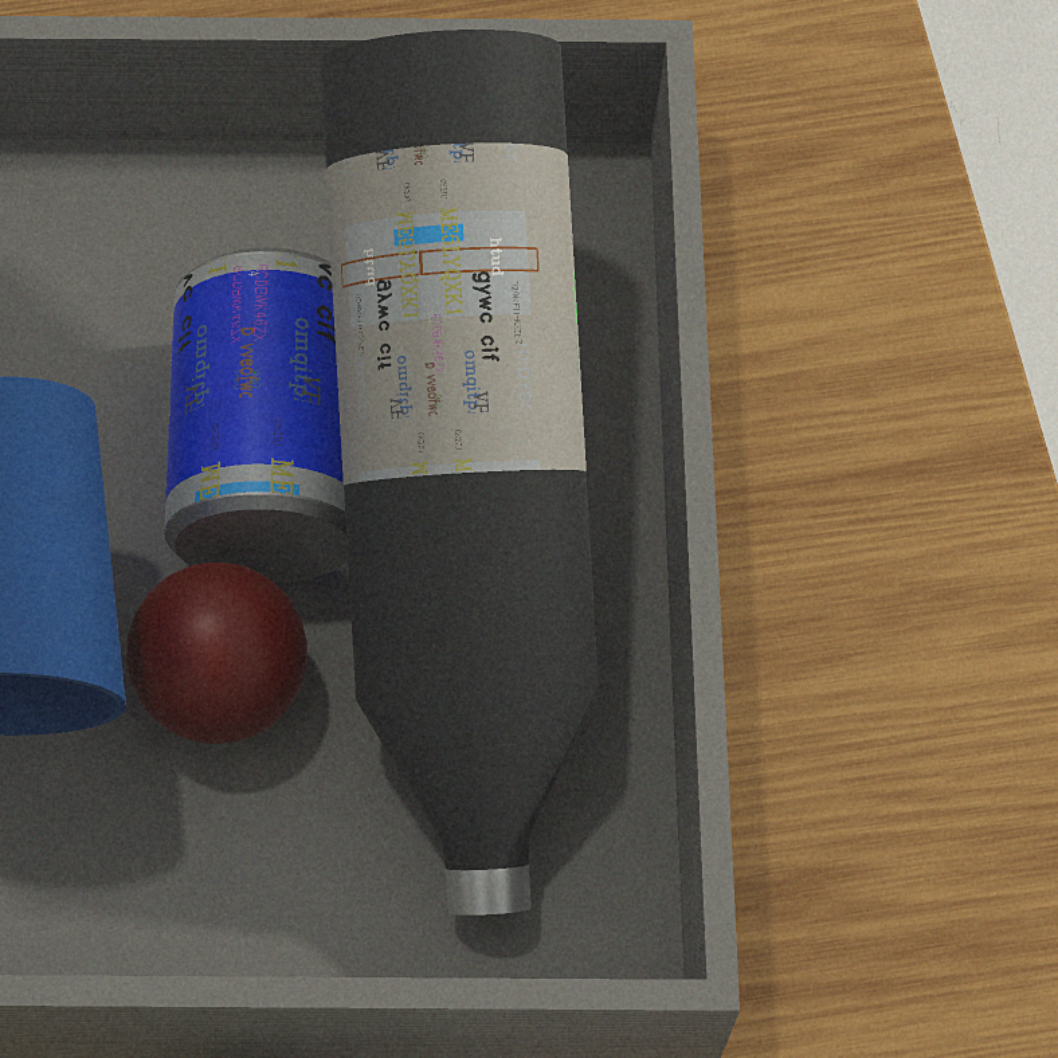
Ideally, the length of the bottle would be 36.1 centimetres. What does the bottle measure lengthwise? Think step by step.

Distance from the camera ≈ 103.7 cm
Opposite edges: (439, 32), (490, 914)
Apparent span = √((490 − 439)² + (914 − 32)²) = 883 px
Focal length ≈ 2940 px
Actual span = distance from the camera × apparent span ÷ focal length = 103.7 × 883 ÷ 2940 = 31.1 cm
